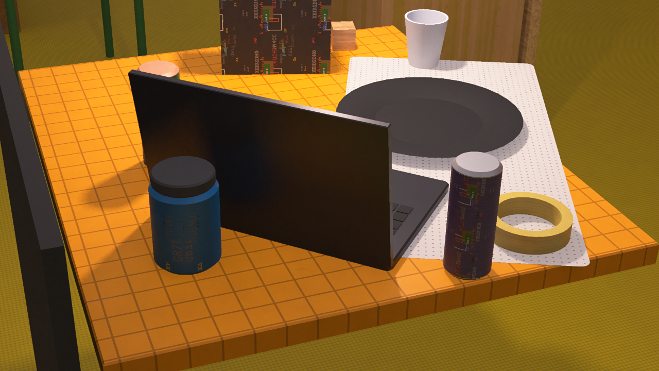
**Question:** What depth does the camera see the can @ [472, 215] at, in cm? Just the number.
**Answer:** 105

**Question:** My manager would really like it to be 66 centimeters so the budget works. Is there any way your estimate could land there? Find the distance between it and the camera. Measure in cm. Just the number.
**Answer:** 105

